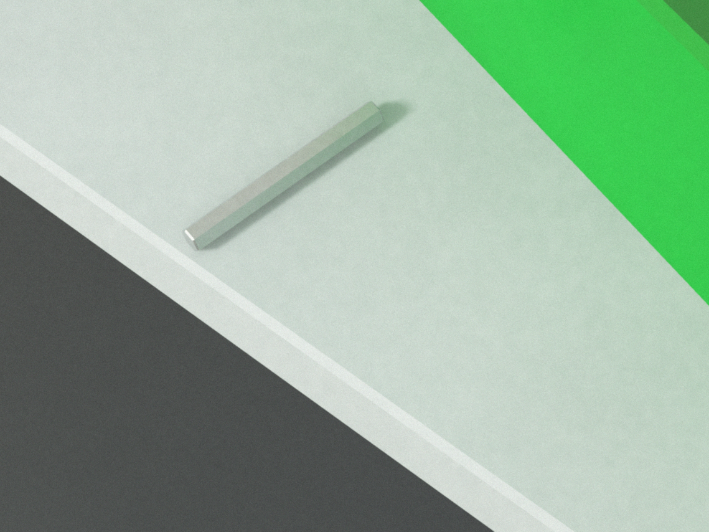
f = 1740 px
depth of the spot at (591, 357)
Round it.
0.41 m
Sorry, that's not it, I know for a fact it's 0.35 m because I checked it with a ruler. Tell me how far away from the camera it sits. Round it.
0.35 m
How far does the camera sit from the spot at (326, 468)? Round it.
1 m
